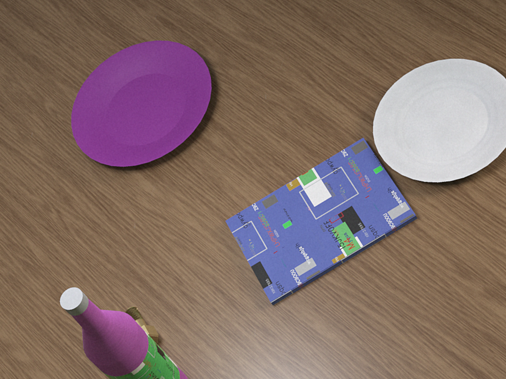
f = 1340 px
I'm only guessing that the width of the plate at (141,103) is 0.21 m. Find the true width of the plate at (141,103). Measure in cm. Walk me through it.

Depth: about 212.6 cm
Edge pixels: (81, 149), (200, 57)
Size in pixels = sqrt((200 - 81)^2 + (149 - 57)^2) = 150 px
Actual size = depth * size in pixels / focal length = 212.6 * 150 / 1340 = 23.8 cm
